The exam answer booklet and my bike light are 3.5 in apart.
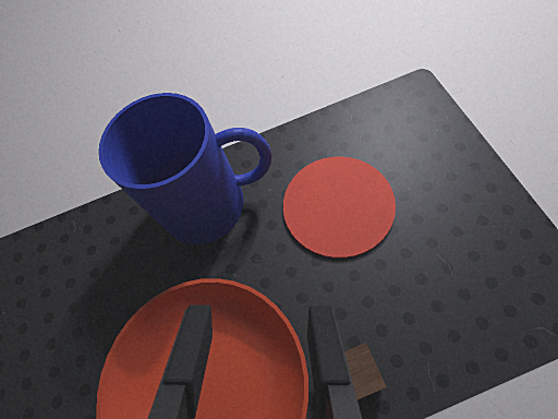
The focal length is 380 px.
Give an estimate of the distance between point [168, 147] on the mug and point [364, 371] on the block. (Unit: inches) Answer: ~9.4 in
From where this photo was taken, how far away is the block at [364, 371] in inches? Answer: ~10.2 in
